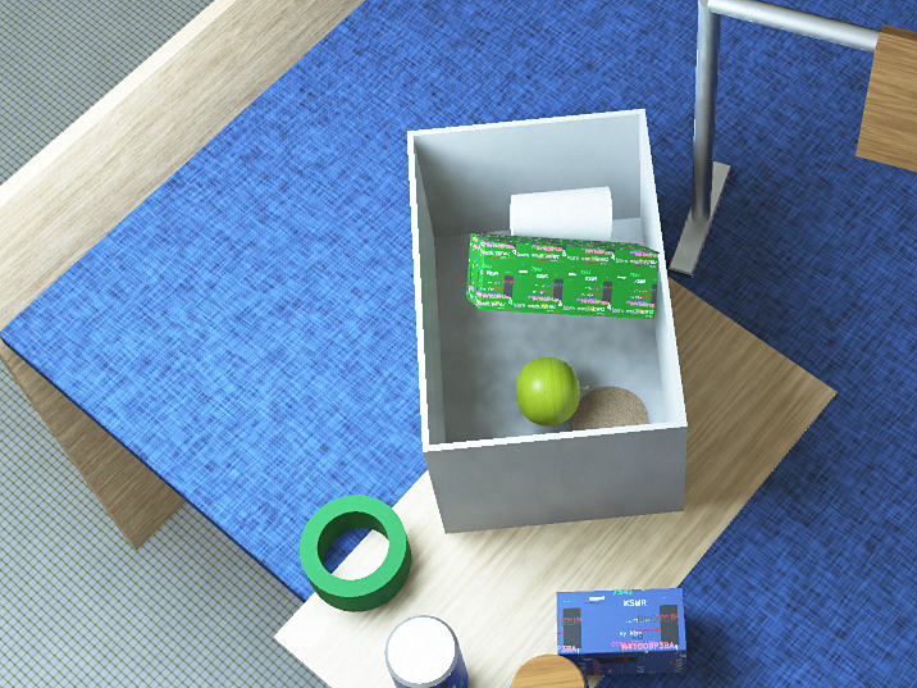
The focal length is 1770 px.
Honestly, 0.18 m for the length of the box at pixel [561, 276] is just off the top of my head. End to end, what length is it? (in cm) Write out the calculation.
Distance from the camera ≈ 183.9 cm
Opposite edges: (467, 271), (655, 282)
Size in the image = √((655 - 467)² + (282 - 271)²) = 188 px
Real size = distance from the camera × size in the image / focal length = 183.9 × 188 / 1770 = 19.5 cm
